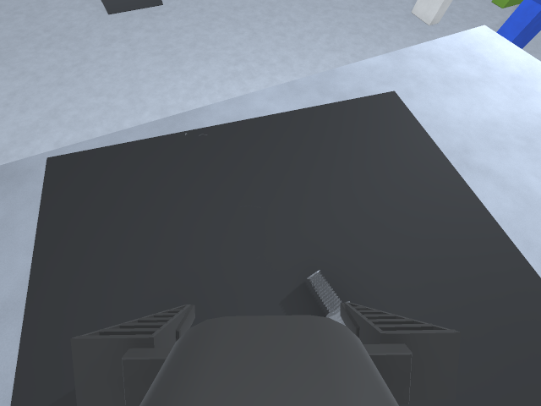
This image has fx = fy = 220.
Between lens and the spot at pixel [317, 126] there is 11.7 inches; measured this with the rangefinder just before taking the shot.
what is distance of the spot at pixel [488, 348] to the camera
Along the camera's viewing axis, the spot at pixel [488, 348] is 7.6 inches out.
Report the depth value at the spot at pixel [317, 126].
The camera is separated from the spot at pixel [317, 126] by 11.7 inches.
